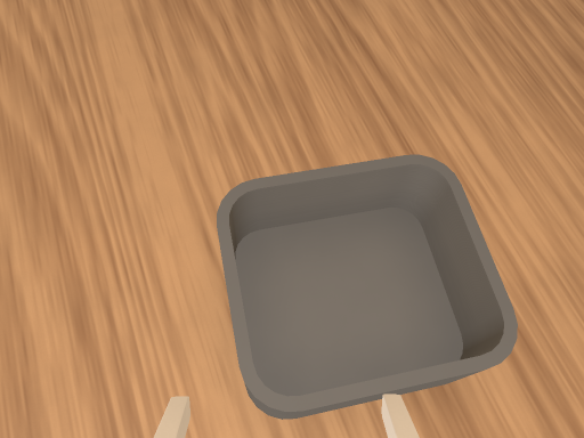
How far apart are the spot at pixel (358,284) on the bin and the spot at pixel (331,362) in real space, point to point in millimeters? 55 mm
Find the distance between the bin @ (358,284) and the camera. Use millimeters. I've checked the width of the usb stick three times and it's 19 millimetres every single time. 321 mm
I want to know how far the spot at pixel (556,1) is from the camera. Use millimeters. 461 mm
